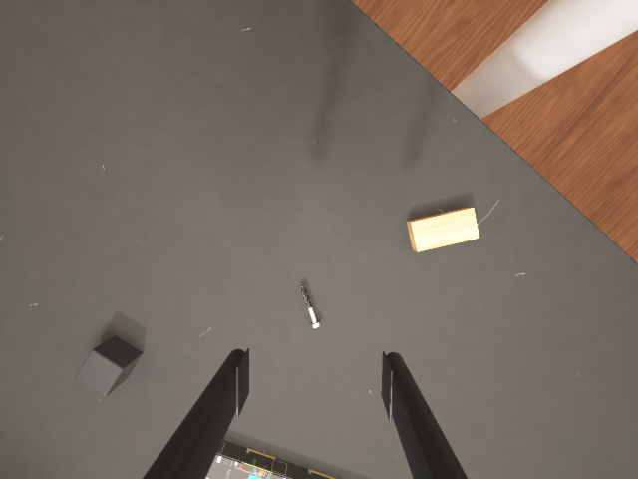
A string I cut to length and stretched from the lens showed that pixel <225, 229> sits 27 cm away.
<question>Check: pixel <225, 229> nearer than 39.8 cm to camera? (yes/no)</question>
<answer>Yes.</answer>
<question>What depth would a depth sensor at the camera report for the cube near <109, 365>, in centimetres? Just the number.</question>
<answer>25.5</answer>
